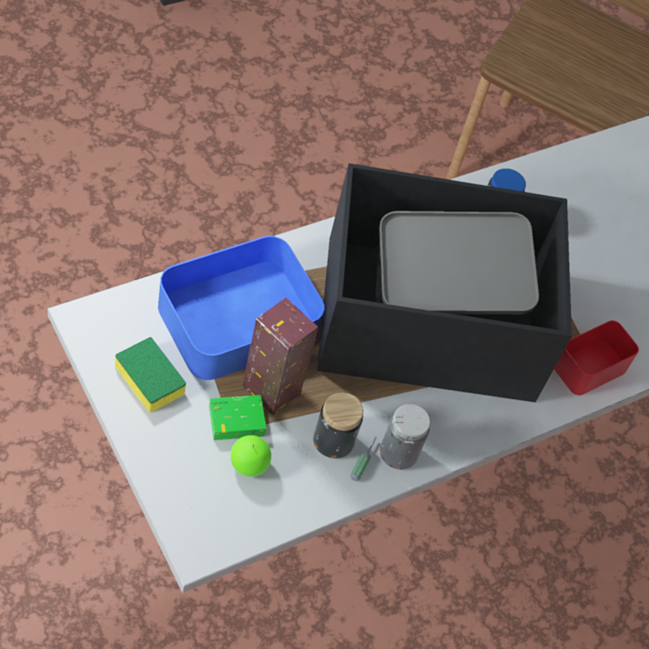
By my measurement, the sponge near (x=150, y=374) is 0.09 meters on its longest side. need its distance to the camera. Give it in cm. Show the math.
Actual size ~ 9.0 cm, as given
Opposite edges: (130, 347), (170, 401)
Apparent size = sqrt((170 - 130)**2 + (401 - 347)**2) = 67 px
Focal length ~ 1360 px
Distance from the camera = focal length * actual size / apparent size = 1360 * 9.0 / 67 = 182.7 cm
